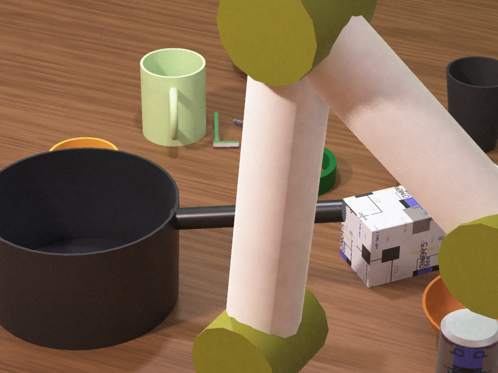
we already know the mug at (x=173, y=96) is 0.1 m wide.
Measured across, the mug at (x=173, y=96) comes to 0.1 m.
